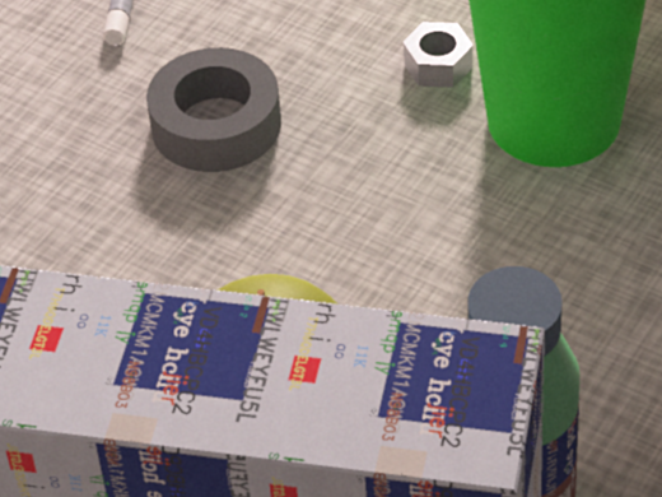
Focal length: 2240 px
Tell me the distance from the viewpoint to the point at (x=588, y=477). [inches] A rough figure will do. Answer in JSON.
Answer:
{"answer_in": 32}
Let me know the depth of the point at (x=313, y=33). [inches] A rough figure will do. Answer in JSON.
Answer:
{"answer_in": 39}
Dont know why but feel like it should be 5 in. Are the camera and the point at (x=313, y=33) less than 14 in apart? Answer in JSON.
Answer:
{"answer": false}
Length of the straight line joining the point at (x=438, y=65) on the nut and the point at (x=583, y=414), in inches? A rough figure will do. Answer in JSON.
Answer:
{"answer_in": 7}
